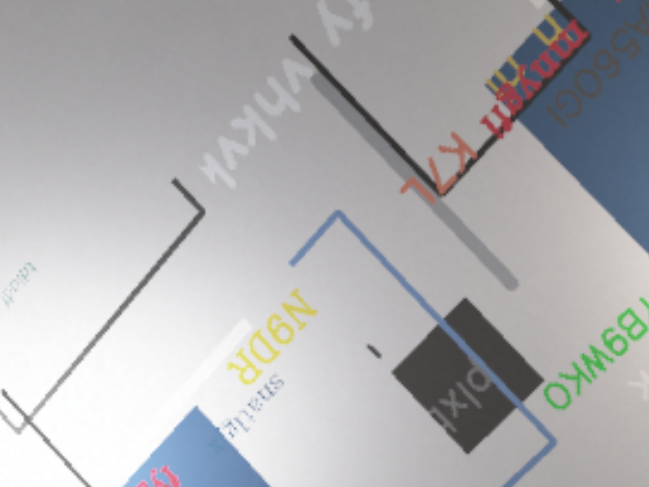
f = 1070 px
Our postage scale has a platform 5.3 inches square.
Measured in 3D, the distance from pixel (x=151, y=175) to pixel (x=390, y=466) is 4 inches.
